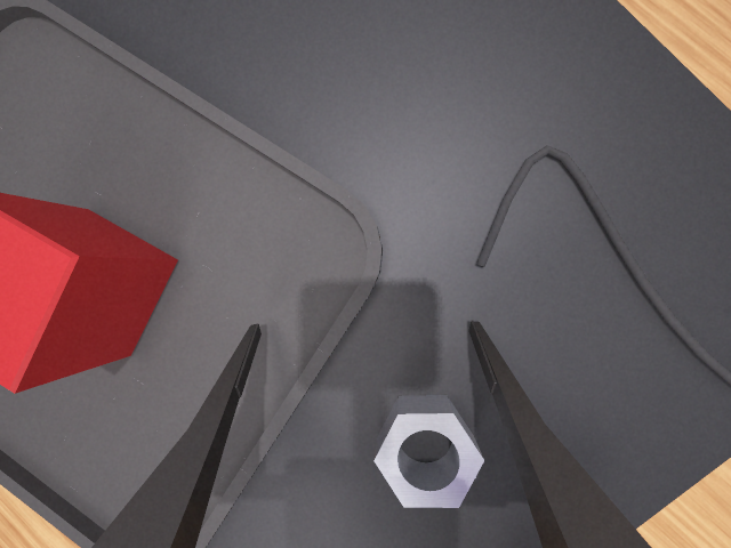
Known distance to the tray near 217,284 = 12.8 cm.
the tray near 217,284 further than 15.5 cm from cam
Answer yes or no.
no
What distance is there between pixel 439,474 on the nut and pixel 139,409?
~11.5 cm
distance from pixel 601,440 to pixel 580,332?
~3.8 cm
